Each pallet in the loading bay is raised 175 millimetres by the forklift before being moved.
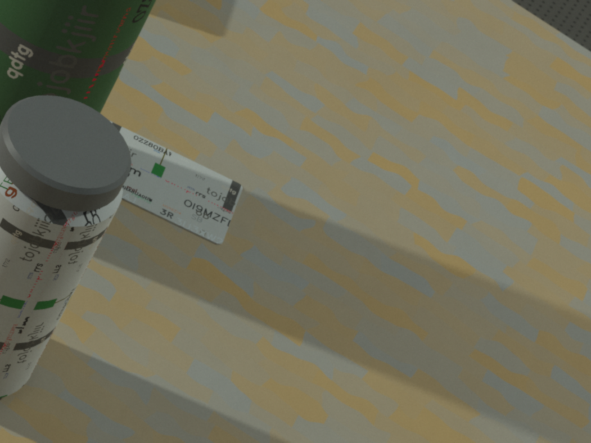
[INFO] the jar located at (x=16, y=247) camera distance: 1079 millimetres
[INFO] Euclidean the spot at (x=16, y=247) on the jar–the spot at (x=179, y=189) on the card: 248 millimetres
